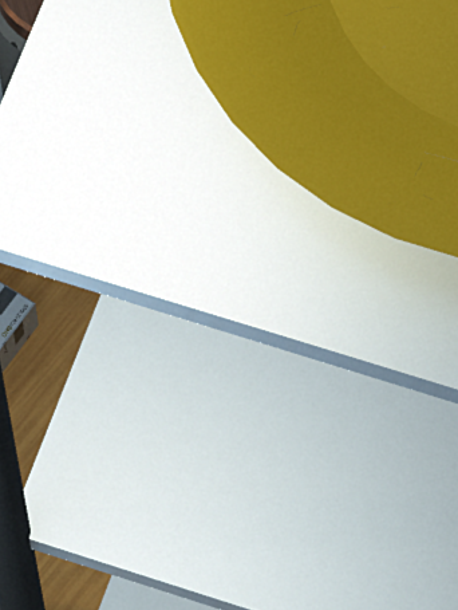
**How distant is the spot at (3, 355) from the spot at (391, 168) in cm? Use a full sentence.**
A straight line from the spot at (391, 168) to the spot at (3, 355) would be 59.7 cm long.

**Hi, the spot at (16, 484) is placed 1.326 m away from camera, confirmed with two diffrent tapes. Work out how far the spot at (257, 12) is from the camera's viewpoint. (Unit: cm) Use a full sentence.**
The range from the camera to the spot at (257, 12) is 115.9 cm.

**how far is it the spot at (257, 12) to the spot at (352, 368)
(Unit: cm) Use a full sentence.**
The 3D distance between the spot at (257, 12) and the spot at (352, 368) comes to 12.4 cm.

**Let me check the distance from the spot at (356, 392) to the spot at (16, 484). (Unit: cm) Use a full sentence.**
A straight line from the spot at (356, 392) to the spot at (16, 484) would be 15.8 cm long.

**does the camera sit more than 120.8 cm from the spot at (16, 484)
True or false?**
True

